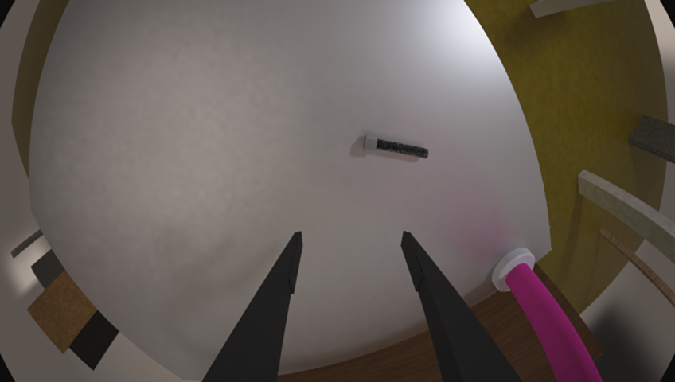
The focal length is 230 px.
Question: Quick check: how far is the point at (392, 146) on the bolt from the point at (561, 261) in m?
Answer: roughly 2.557 m

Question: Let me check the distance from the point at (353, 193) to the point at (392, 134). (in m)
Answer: roughly 0.084 m

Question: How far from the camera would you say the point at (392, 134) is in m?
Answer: roughly 0.252 m

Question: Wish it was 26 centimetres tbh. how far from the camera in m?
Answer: roughly 0.252 m

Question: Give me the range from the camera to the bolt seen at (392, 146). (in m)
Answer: roughly 0.244 m

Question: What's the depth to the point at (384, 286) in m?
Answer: roughly 0.338 m

